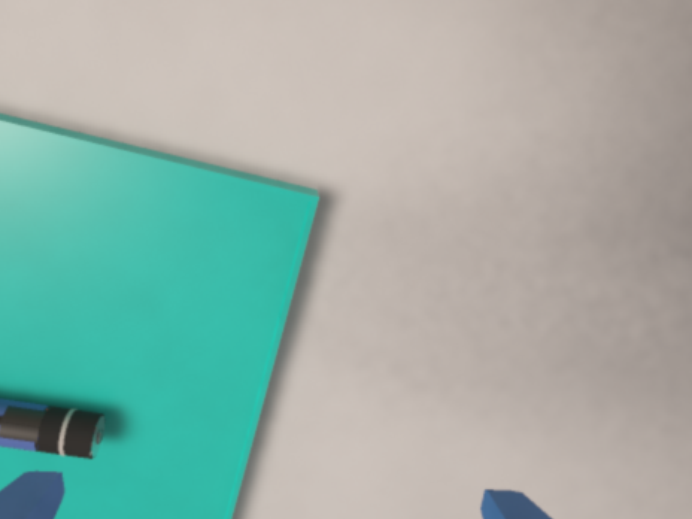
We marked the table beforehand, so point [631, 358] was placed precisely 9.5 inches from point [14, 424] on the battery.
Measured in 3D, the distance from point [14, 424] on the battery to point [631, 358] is 9.5 inches.
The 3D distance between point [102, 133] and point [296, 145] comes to 2.6 inches.
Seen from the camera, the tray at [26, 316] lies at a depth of 7.4 inches.
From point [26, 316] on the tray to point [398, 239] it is 5.6 inches.
